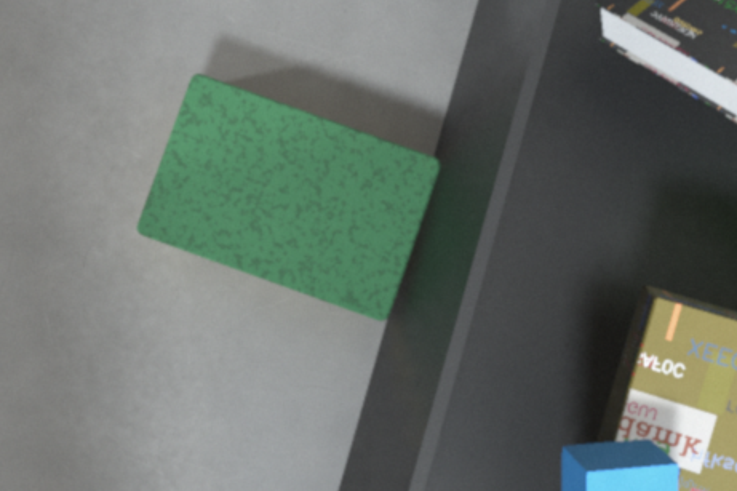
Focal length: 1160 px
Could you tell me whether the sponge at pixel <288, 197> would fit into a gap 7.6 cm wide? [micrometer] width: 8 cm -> No.
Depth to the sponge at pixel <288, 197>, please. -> Depth: 54.2 cm.
